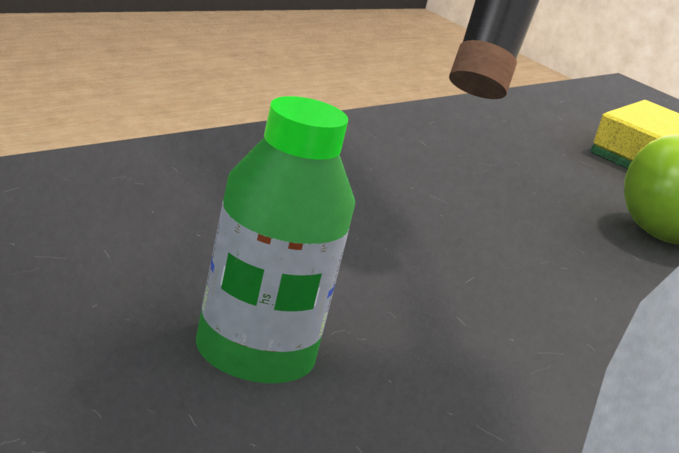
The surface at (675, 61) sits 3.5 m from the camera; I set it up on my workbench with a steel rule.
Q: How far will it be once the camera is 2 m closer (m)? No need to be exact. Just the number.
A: 1.5
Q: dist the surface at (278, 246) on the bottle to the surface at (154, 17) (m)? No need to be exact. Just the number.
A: 3.03
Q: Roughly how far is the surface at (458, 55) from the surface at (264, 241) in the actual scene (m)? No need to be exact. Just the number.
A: 0.19
